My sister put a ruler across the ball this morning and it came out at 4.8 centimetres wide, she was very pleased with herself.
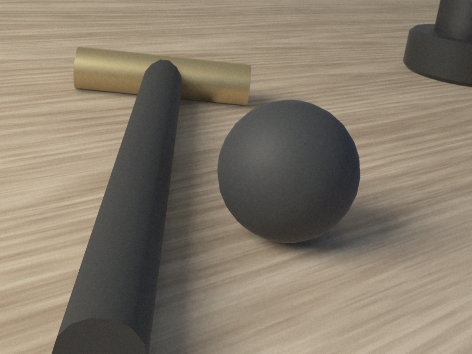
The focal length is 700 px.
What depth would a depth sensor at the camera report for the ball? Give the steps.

Physical span ≈ 4.8 cm, as given
Edge pixels: (229, 210), (347, 131)
Span in pixels = √((347 − 229)² + (210 − 131)²) = 142 px
Distance from the camera = focal length × physical span / span in pixels = 700 × 4.8 / 142 = 23.7 cm
